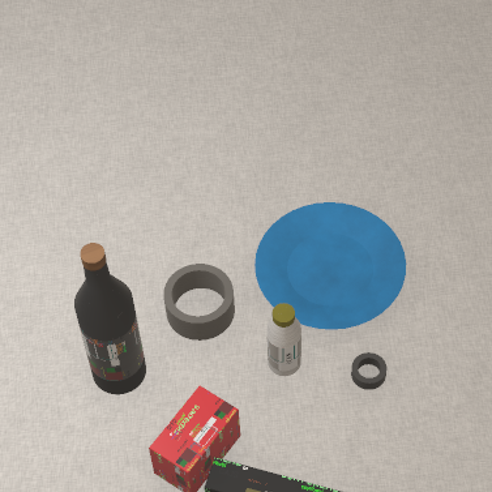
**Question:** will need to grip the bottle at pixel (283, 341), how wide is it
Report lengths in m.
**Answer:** 0.04

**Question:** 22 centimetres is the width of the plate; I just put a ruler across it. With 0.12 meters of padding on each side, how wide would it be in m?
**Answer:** 0.46

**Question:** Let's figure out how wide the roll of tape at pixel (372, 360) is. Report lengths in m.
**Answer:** 0.05

